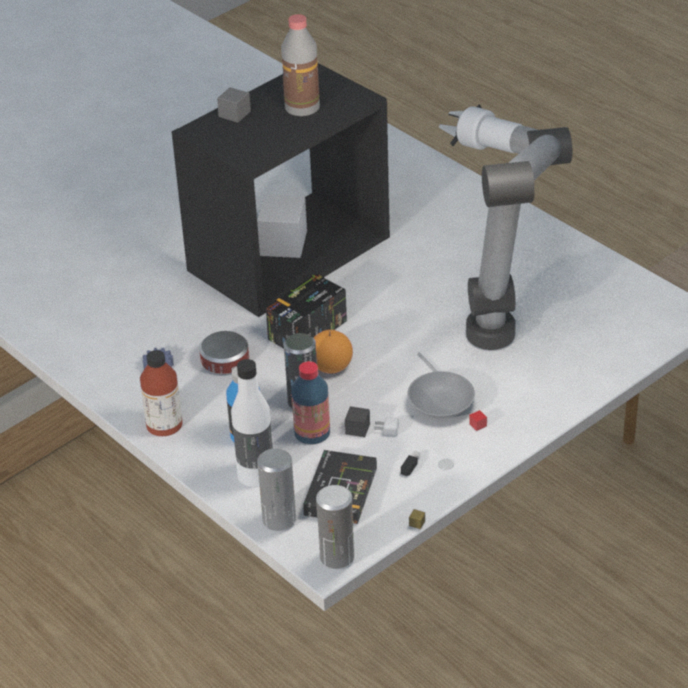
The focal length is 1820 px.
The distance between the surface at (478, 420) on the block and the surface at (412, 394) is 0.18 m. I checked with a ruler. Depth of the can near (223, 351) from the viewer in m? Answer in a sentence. The depth is 4.38 m.
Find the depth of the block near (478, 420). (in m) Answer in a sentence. The camera is 4.18 m from the block near (478, 420).
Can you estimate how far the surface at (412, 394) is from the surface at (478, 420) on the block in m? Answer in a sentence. I get 0.18 m.
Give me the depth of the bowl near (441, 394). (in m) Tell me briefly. Depth: 4.3 m.
